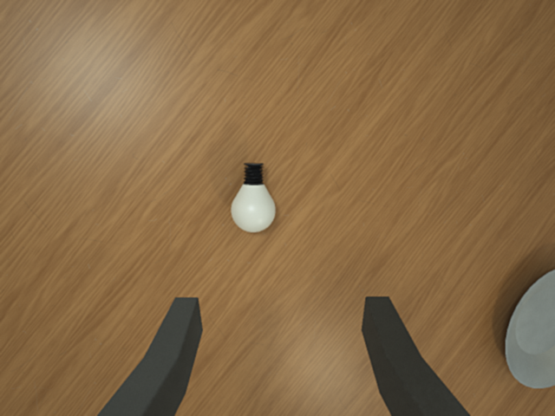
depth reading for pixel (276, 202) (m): 0.3
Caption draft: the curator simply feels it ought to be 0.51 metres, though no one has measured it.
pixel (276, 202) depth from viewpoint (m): 0.3
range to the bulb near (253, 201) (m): 0.26
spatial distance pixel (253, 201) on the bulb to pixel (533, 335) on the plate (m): 0.4
